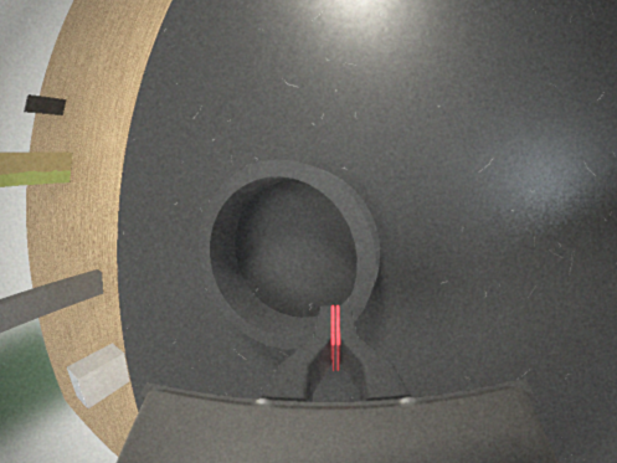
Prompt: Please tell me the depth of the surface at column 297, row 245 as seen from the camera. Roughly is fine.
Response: Roughly 15cm.

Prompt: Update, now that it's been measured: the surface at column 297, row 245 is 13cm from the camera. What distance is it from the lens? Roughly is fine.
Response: The camera is 13cm from the surface at column 297, row 245.

